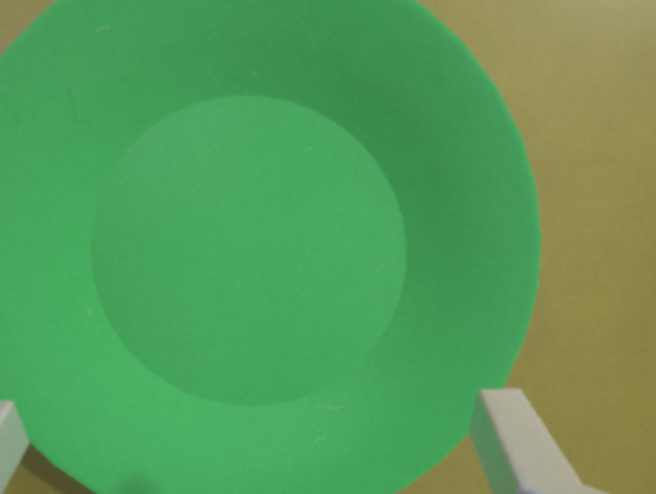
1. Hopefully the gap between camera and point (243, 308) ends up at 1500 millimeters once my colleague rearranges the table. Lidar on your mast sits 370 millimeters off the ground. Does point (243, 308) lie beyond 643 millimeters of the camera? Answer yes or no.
no
